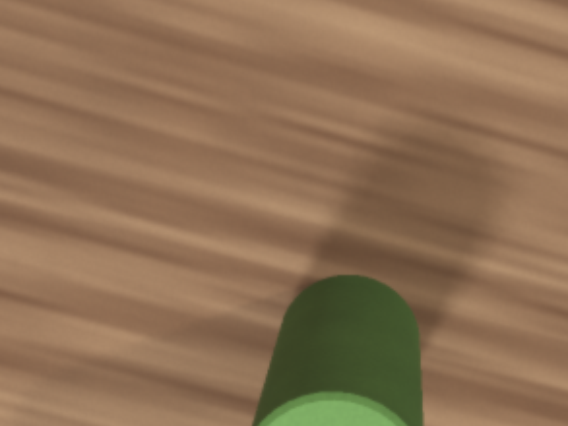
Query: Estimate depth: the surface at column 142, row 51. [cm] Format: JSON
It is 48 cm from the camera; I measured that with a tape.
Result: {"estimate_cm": 48}
